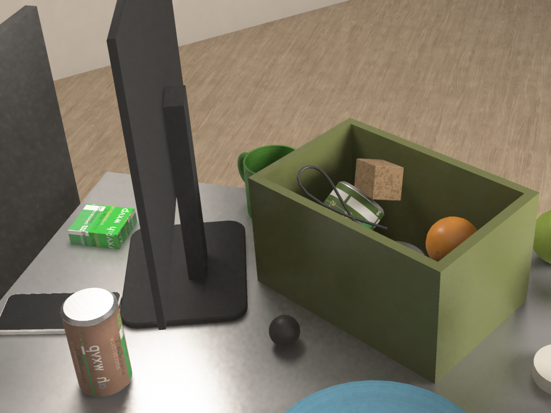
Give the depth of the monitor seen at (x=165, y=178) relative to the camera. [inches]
43 inches

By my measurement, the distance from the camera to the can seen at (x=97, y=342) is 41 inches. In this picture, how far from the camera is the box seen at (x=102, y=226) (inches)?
53 inches

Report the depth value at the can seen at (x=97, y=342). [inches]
41 inches

